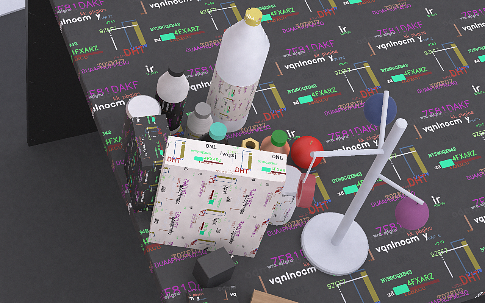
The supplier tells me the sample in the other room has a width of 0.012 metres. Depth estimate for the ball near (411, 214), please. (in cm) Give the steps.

True size ≈ 5.5 cm
Edge pixels: (395, 212), (428, 214)
Size in pixels = √((428 - 395)² + (214 - 212)²) = 33 px
Focal length ≈ 970 px
Depth = focal length × true size / size in pixels = 970 × 5.5 / 33 = 161.7 cm
